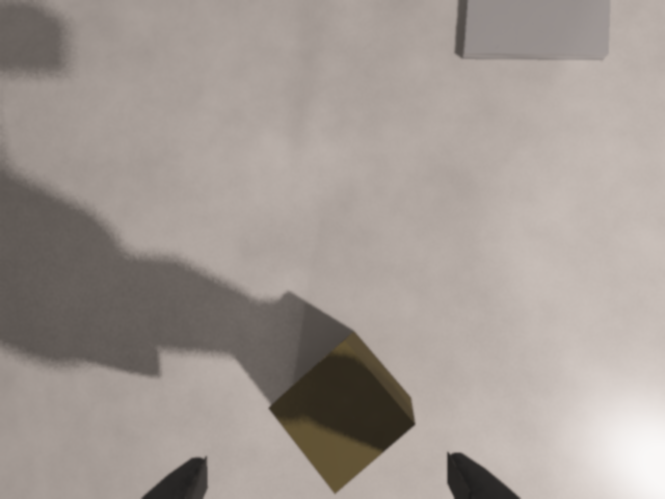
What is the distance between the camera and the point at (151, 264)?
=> around 25.7 centimeters
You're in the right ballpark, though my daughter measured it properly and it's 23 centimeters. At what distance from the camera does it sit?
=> 23 centimeters
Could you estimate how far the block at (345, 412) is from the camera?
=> around 16.5 centimeters
